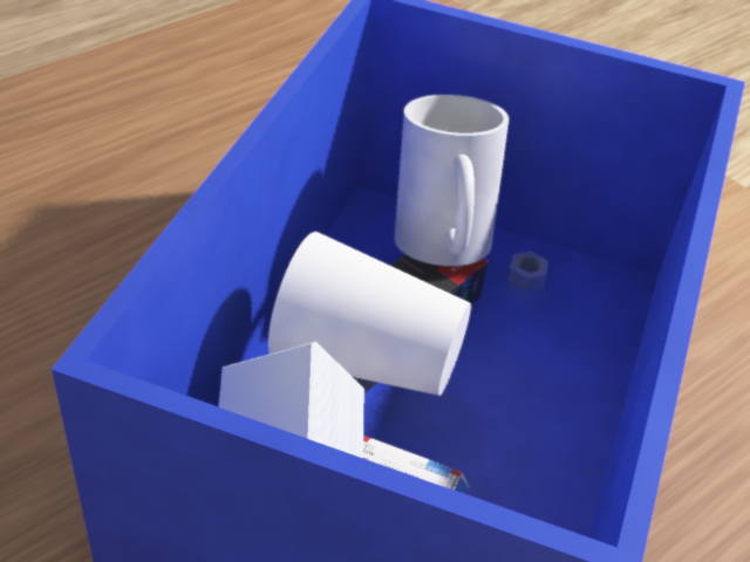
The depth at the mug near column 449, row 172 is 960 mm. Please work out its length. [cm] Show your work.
Distance from the camera = 96.0 cm (given)
Edges: (437, 263), (458, 96)
Size in the image = √((458 - 437)² + (263 - 96)²) = 168 px
Focal length ≈ 1050 px
Actual size = distance from the camera × size in the image / focal length = 96.0 × 168 / 1050 = 15.4 cm
